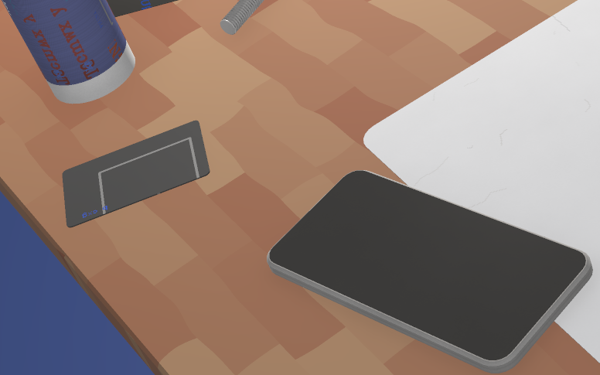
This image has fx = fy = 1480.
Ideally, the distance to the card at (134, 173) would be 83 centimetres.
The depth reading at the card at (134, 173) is 85 centimetres.
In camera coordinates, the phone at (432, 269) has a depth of 70 centimetres.
